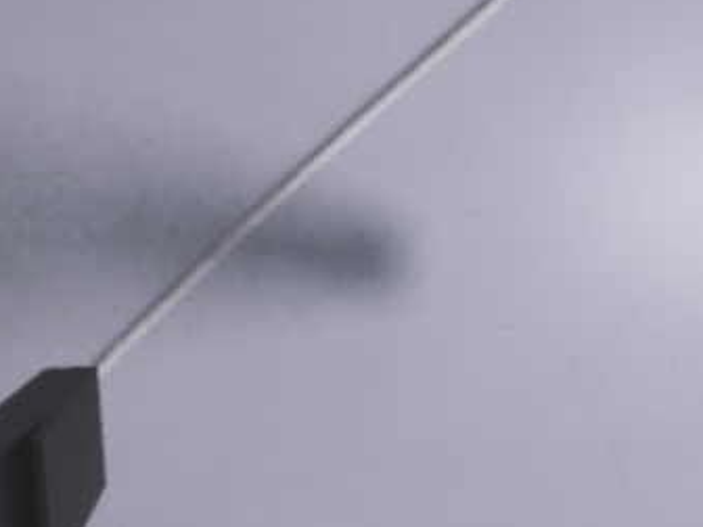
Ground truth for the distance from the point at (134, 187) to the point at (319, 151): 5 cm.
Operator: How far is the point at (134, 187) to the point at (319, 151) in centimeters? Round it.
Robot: 5
